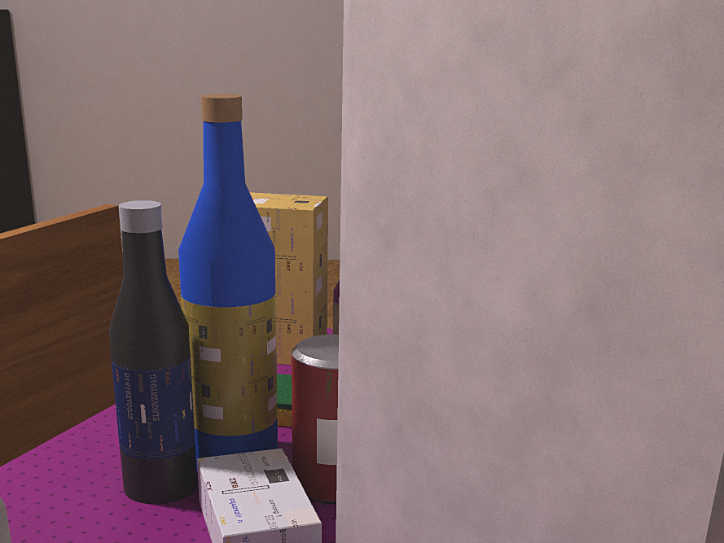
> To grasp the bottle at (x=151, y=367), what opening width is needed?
58mm.
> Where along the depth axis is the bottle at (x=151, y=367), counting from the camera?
682mm.
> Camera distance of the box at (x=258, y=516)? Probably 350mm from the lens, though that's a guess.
635mm.
